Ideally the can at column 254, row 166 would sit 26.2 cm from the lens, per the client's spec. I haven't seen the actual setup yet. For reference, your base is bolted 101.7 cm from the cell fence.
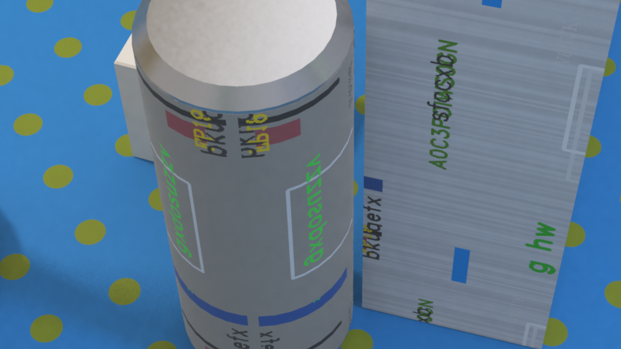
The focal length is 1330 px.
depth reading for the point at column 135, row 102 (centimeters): 43.4
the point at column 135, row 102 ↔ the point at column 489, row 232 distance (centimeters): 13.1
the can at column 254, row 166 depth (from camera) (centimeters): 31.7
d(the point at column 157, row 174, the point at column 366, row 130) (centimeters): 5.6
